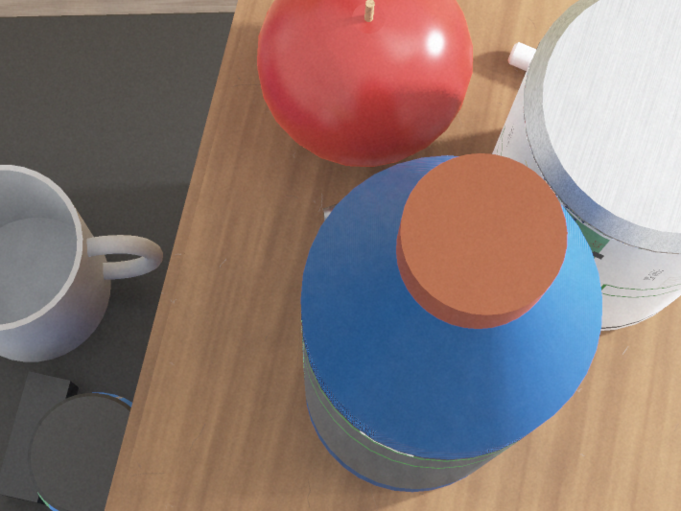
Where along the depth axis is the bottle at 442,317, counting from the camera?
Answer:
0.241 m
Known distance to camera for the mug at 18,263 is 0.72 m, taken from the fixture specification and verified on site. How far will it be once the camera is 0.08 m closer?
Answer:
0.64 m
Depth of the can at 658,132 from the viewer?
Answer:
0.299 m
